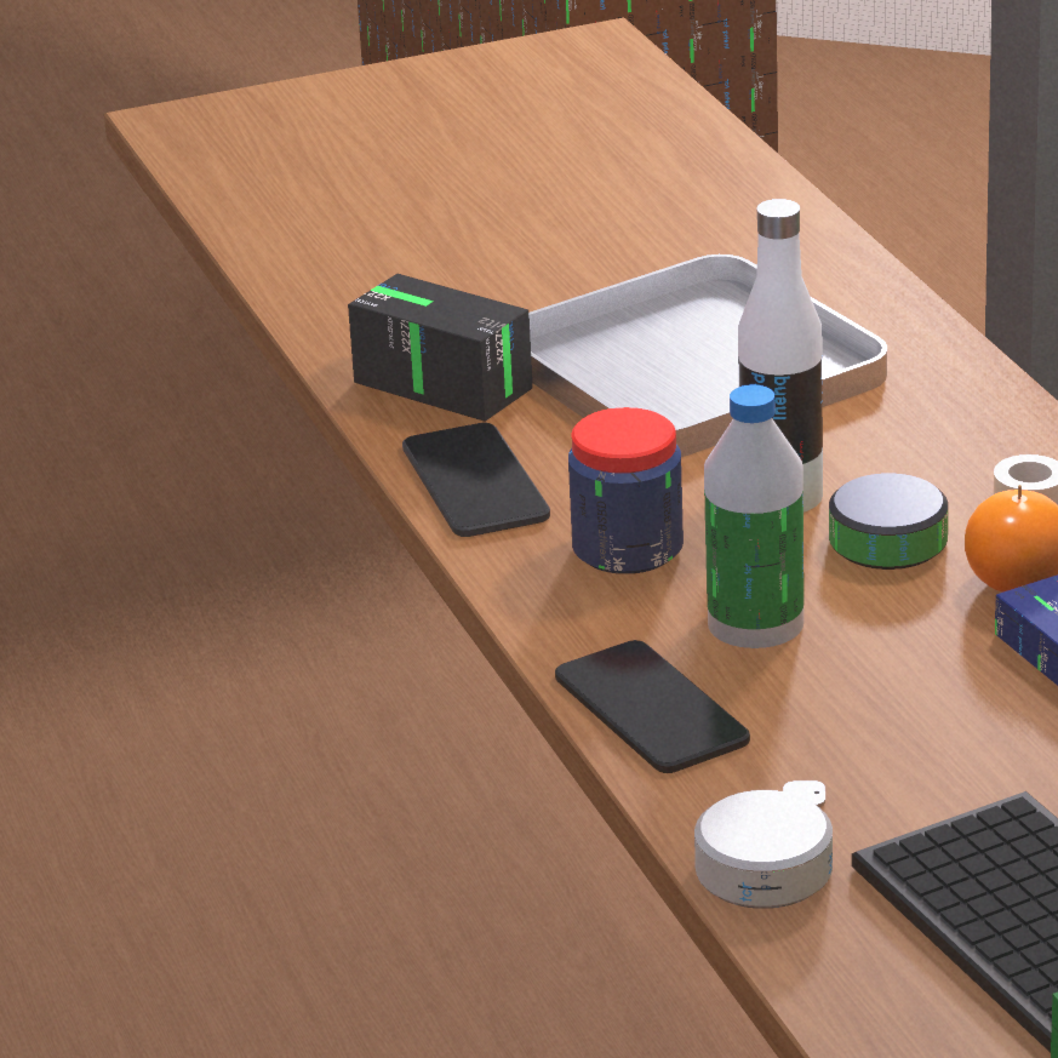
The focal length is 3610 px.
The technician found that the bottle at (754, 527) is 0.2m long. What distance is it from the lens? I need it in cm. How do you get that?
Real size ≈ 20.0 cm (your figure)
Edge pixels: (753, 385), (753, 647)
Size in pixels = 647 − 385 = 262 px
Depth = focal length × real size / size in pixels = 3610 × 20.0 / 262 = 275.6 cm
